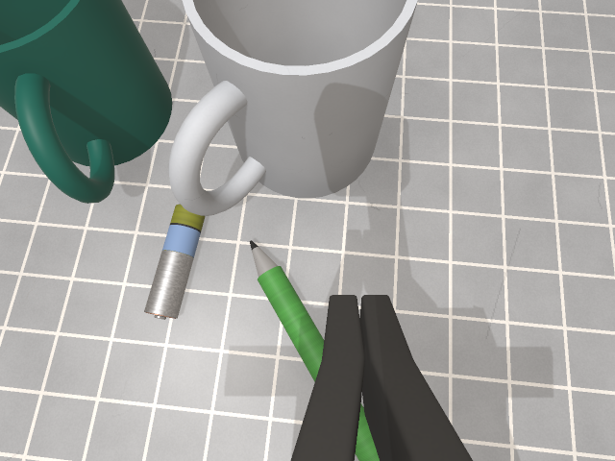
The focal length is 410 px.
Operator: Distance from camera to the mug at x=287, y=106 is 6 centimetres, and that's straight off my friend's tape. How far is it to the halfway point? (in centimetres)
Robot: That comes to 3 cm.
